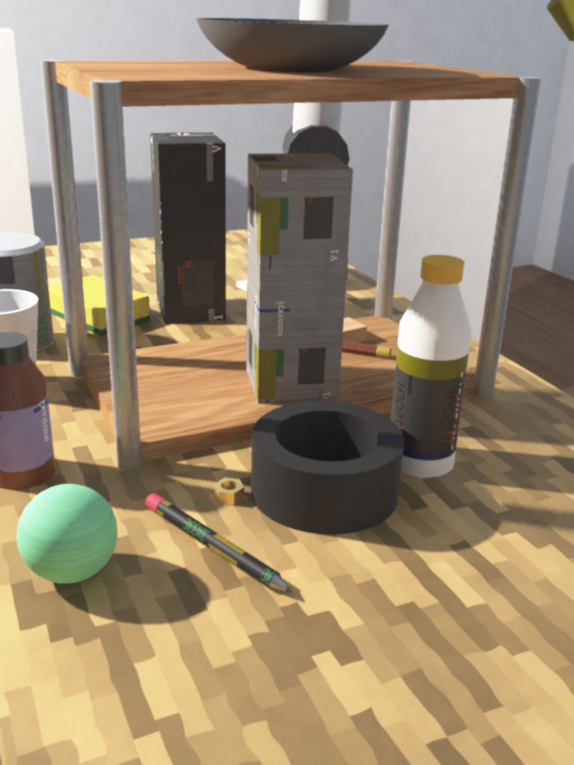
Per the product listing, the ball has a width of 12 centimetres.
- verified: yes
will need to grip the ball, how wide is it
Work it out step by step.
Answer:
Actual size = 12.0 cm (as stated)
So the width is 12.0 cm.
